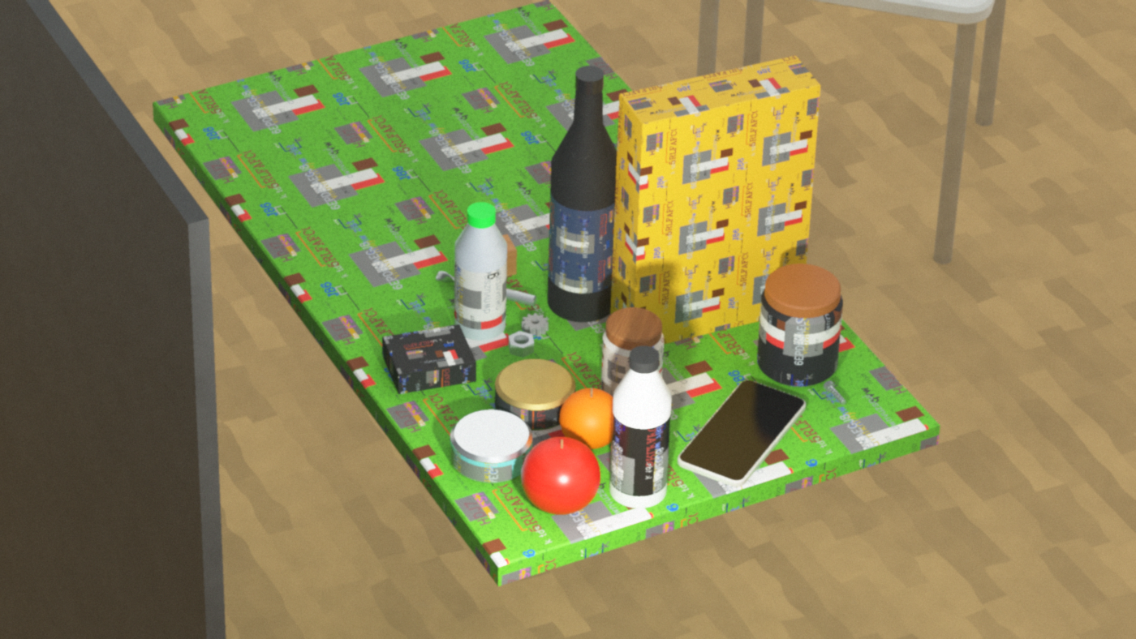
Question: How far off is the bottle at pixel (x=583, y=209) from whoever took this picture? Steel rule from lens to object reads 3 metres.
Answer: 3 metres.

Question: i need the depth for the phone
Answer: 2.95 metres.

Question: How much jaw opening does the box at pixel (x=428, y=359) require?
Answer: 0.07 metres.

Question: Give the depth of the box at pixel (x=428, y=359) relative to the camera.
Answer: 2.99 metres.

